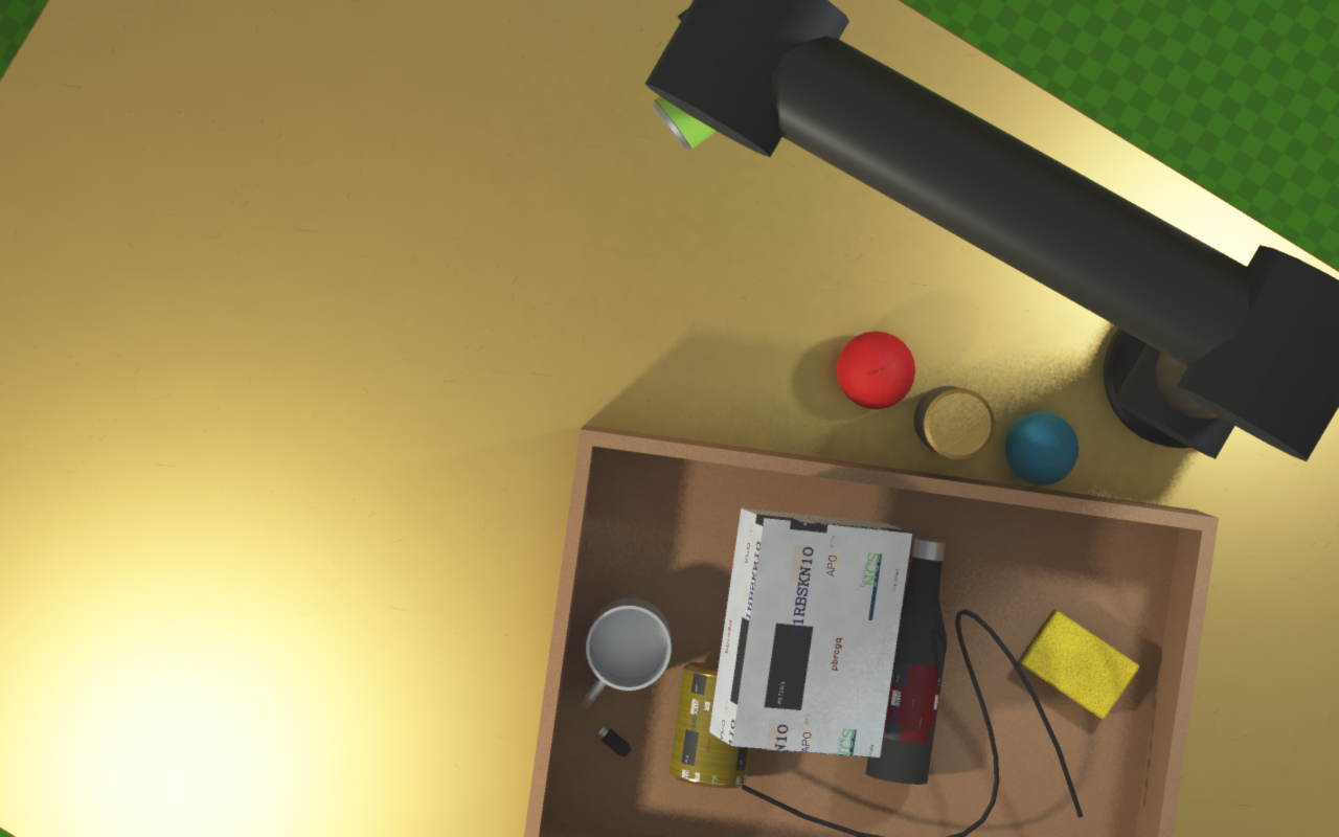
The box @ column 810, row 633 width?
~0.16 metres
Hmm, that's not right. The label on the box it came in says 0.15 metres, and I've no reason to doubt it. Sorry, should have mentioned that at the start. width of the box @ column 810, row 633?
0.15 metres
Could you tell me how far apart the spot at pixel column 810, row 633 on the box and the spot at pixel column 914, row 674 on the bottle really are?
~0.15 metres
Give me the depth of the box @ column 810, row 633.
~2.52 metres
